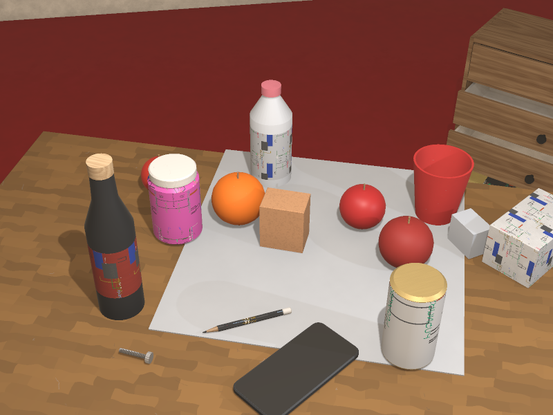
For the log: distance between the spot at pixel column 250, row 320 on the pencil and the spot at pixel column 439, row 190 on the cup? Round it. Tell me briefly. My estimate is 34 centimeters.
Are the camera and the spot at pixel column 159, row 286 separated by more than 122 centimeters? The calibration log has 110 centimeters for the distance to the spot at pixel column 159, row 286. nope
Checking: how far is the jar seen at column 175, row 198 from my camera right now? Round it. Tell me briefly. 111 centimeters from the camera.
